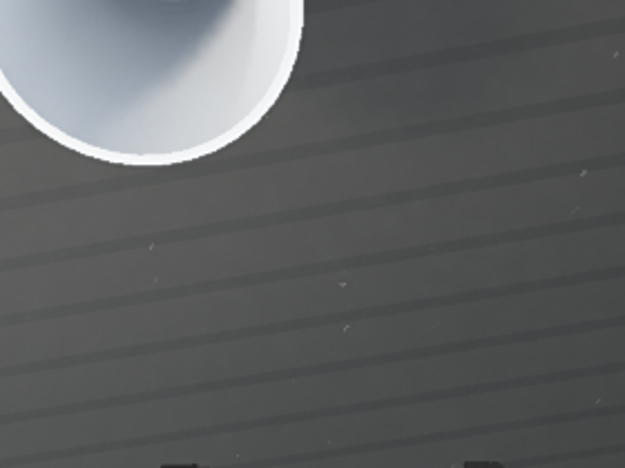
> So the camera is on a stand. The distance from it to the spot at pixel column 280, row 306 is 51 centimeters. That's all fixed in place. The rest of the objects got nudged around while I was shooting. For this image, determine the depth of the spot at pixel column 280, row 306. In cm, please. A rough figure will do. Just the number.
51
